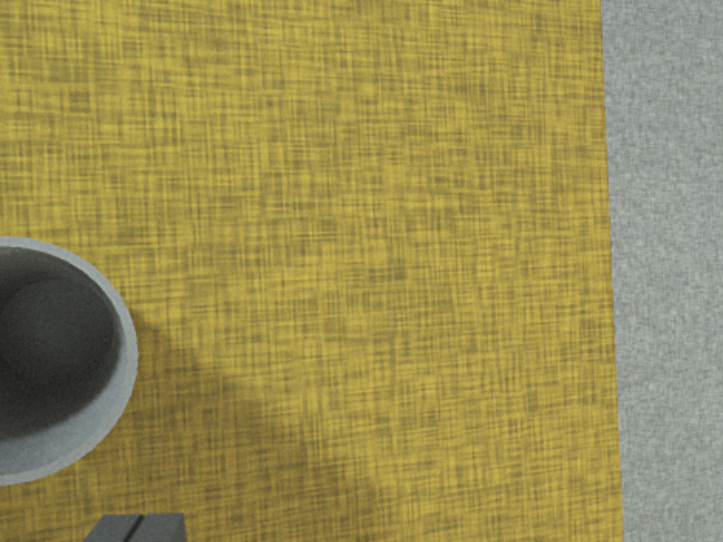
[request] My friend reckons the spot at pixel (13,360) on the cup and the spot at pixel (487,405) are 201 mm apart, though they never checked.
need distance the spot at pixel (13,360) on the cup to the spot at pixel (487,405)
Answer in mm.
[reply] 223 millimeters
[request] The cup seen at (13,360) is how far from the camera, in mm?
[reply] 305 millimeters
